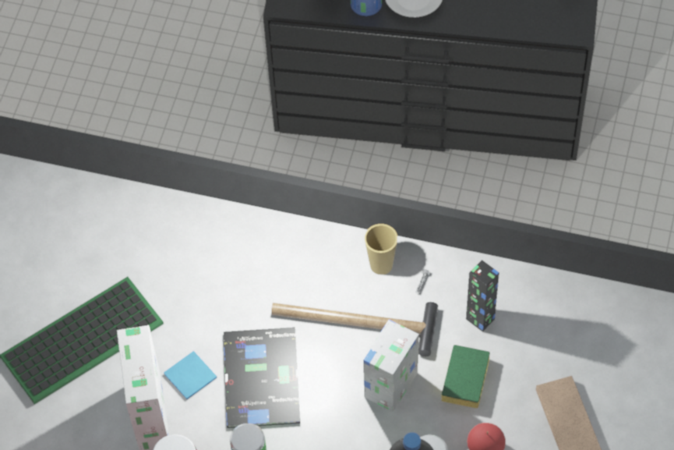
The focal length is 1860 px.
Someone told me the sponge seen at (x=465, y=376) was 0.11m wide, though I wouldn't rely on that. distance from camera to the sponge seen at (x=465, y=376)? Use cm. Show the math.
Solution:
Real span ≈ 7.5 cm
Opposite edges: (446, 372), (484, 380)
Span in the image = sqrt((484 - 446)^2 + (380 - 372)^2) = 39 px
Distance from the camera = focal length * real span / span in the image = 1860 * 7.5 / 39 = 357.7 cm
